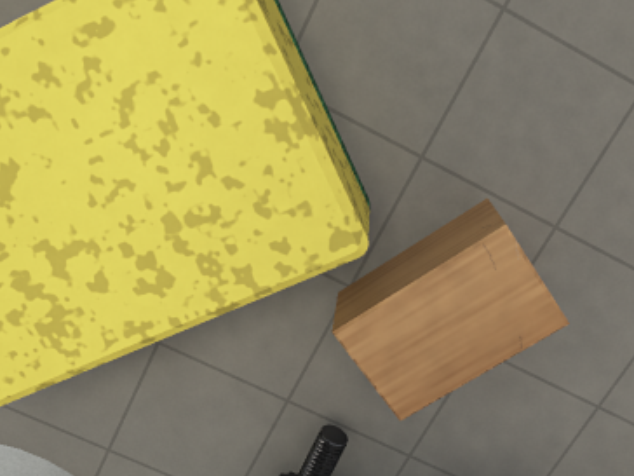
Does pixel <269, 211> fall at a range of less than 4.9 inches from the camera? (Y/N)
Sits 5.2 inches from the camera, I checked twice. N
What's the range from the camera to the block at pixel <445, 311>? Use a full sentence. In camera coordinates, the block at pixel <445, 311> has a depth of 5.8 inches.
